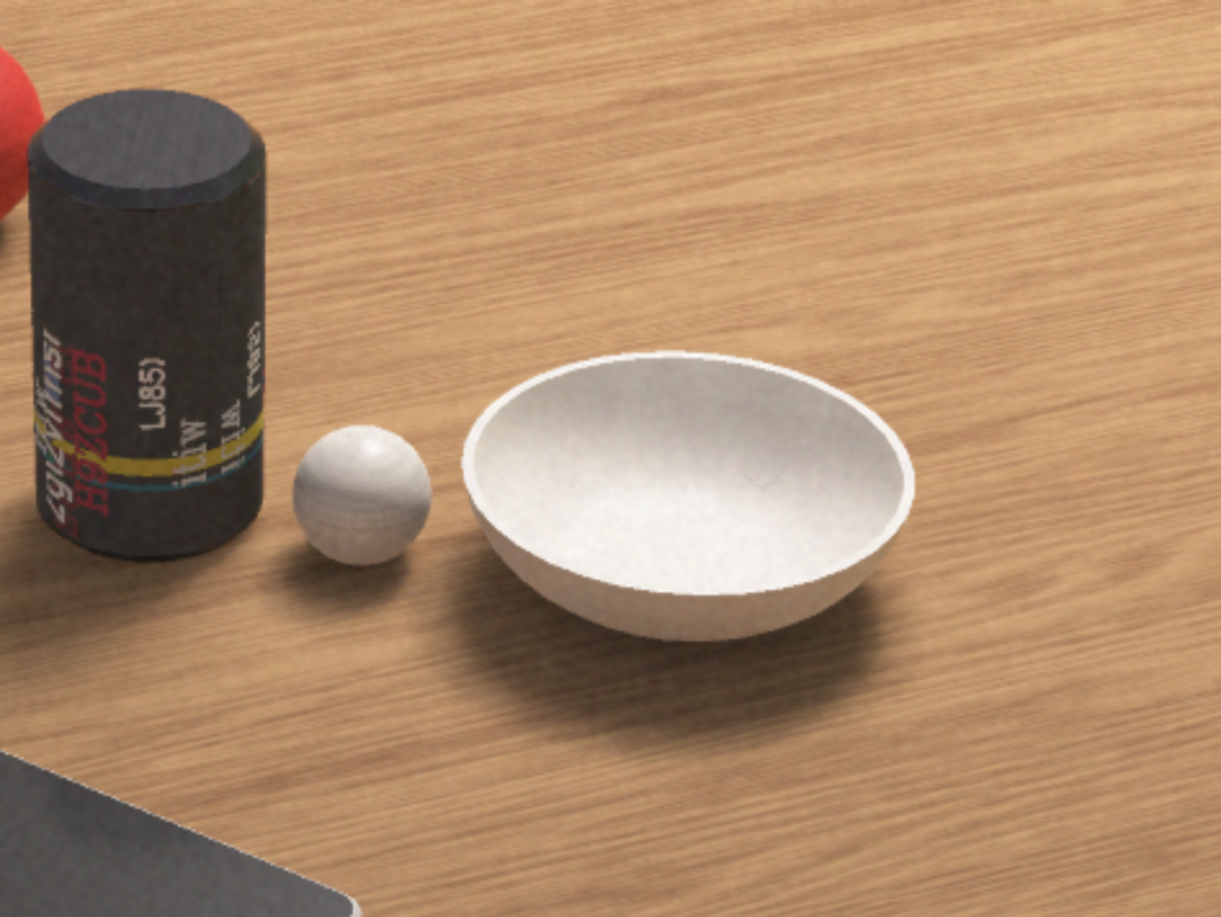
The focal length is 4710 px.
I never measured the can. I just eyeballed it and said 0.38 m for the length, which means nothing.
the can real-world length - 0.13 m.
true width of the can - 0.06 m.
